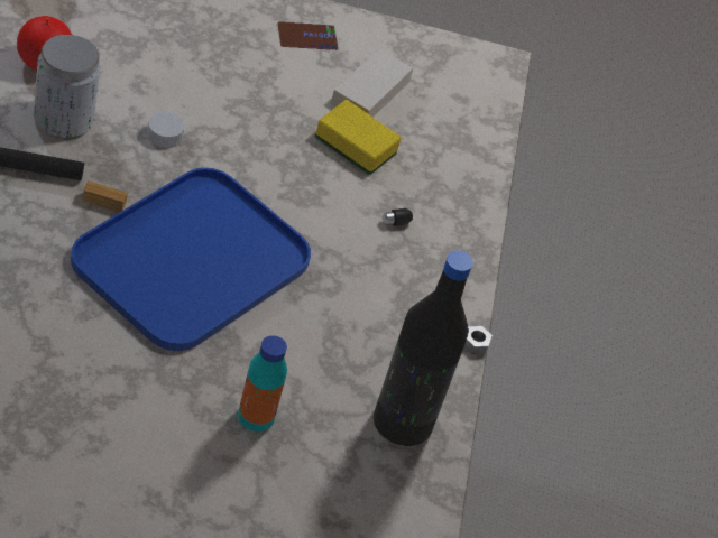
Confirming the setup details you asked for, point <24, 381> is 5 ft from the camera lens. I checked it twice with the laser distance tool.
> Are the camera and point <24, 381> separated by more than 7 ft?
No
